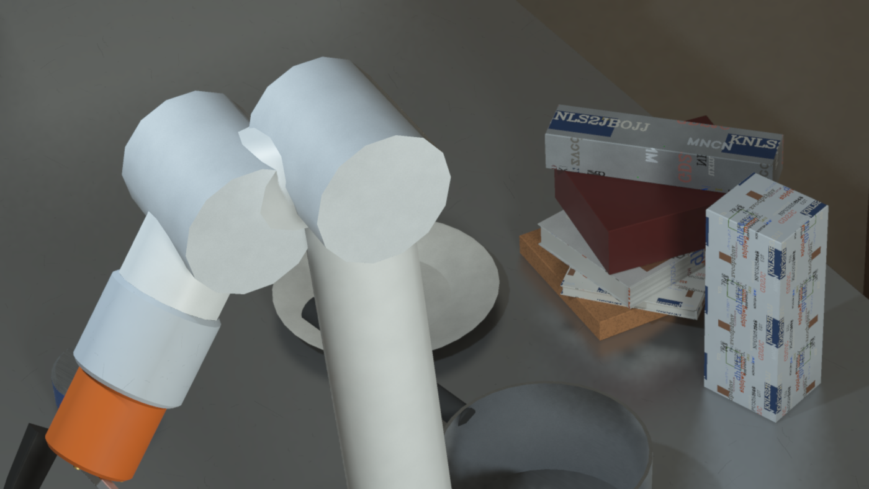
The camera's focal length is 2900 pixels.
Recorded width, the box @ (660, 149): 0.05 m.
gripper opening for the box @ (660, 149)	0.05 m
